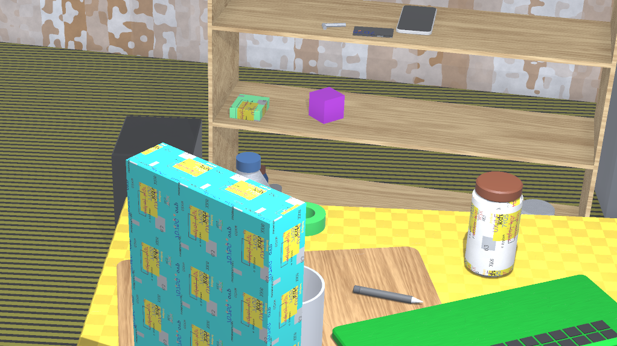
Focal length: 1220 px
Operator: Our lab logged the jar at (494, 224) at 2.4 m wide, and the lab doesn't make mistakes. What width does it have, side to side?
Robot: I think there's been a mix-up: it looks like 2.4 inches, not 2.4 m.
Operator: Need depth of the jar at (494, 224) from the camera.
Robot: approx. 58.3 inches
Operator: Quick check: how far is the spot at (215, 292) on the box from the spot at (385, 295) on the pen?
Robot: approx. 14.2 inches
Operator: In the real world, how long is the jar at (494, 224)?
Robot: approx. 5.2 inches
